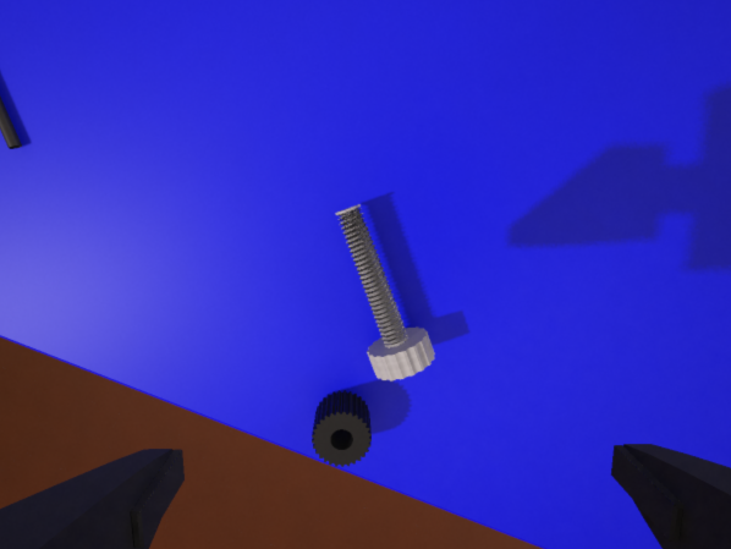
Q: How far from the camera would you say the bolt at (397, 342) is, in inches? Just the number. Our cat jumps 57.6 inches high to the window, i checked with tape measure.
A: 6.5
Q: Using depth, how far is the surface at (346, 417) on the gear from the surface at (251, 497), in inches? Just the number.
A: 13.3
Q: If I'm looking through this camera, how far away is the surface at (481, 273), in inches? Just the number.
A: 7
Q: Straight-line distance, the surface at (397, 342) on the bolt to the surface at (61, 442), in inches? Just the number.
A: 15.6
